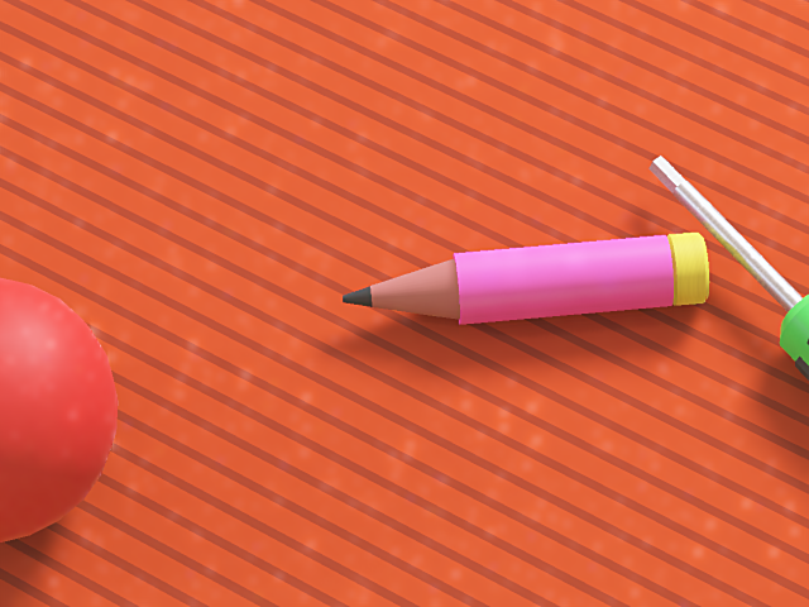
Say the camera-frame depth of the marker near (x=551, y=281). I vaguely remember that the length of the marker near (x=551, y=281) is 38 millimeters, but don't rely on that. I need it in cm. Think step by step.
Real size ≈ 9.1 cm
Edges: (342, 299), (708, 267)
Size in pixels = √((708 − 342)² + (299 − 267)²) = 367 px
Focal length ≈ 2790 px
Depth = focal length × real size ÷ size in pixels = 2790 × 9.1 ÷ 367 = 69.2 cm
